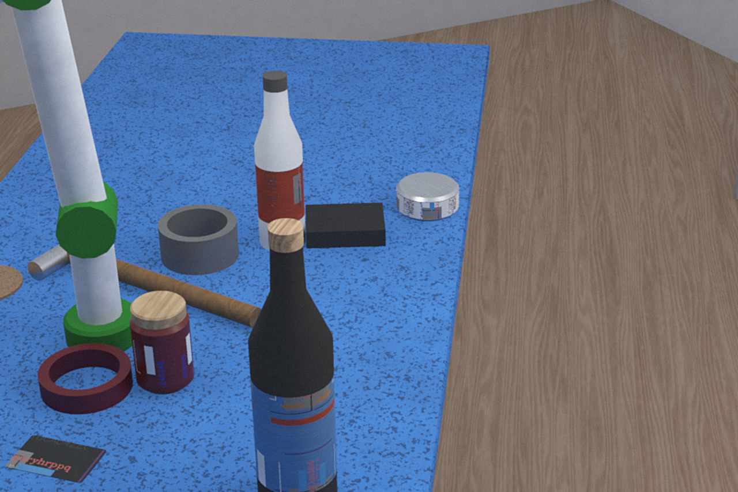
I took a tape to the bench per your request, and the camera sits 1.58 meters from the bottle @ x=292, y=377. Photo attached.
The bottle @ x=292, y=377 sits 1.58 meters from the camera.
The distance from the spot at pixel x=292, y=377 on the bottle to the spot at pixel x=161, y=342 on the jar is 0.38 meters.
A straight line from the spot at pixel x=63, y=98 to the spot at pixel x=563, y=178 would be 3.21 meters long.
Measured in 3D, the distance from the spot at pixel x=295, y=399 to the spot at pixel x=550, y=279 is 2.71 meters.
